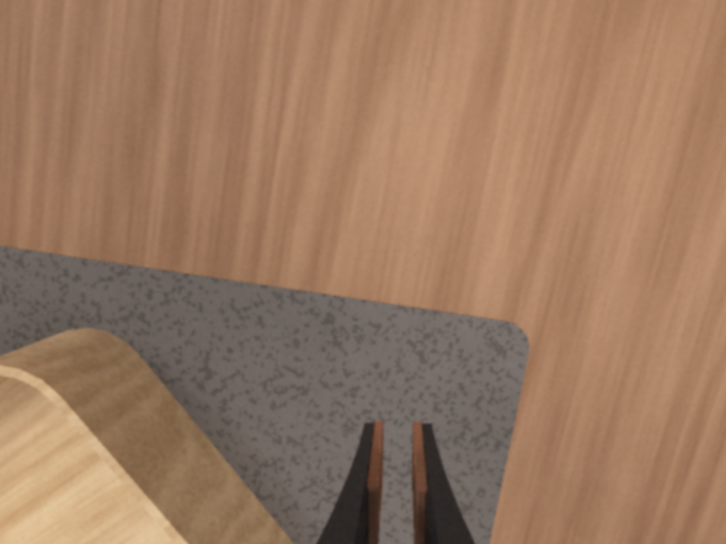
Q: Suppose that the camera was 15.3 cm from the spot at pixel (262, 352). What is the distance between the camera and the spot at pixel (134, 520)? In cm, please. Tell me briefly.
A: 16.6 cm from the camera.
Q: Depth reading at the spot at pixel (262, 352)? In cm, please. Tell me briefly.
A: 15.3 cm.
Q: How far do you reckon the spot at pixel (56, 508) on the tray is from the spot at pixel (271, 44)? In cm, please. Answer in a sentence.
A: I get 18.6 cm.
